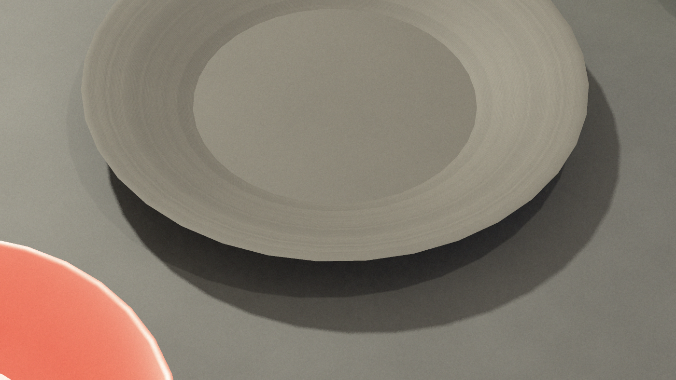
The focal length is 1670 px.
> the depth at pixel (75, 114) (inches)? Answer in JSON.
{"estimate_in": 27.1}
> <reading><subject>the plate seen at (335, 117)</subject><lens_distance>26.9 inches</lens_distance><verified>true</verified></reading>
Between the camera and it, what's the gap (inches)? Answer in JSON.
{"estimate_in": 26.9}
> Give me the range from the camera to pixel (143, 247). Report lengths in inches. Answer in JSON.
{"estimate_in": 25.1}
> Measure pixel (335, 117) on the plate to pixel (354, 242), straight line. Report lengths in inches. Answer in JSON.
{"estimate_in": 3.2}
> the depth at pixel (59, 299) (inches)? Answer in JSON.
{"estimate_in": 23.4}
